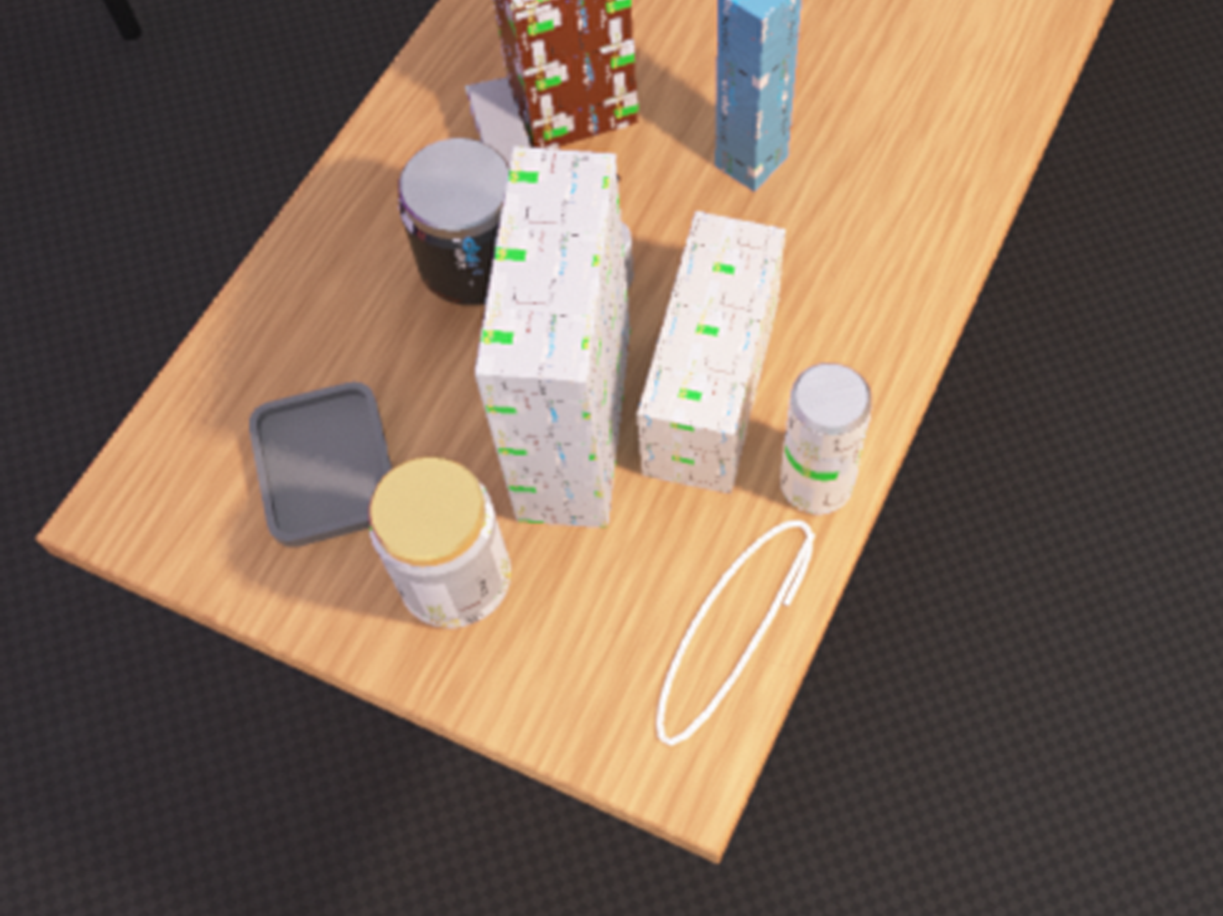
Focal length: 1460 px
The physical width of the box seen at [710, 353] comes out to 7cm.
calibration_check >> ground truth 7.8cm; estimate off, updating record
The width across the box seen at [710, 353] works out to 7.8cm.
